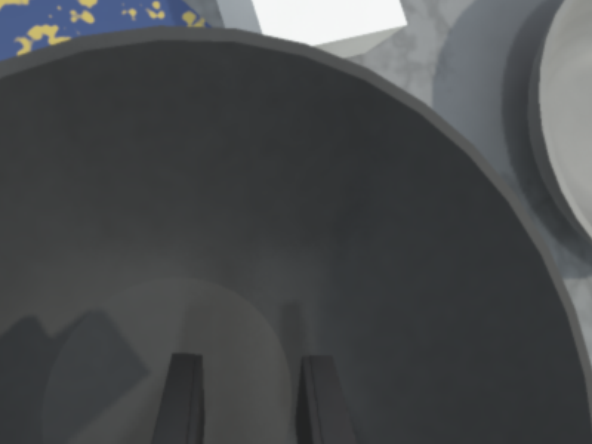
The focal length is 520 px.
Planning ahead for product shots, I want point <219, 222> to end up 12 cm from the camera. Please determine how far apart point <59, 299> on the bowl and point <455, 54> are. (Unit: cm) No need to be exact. around 18 cm
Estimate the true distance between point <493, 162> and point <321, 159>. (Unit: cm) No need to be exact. around 11 cm
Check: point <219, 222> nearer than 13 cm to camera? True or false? false
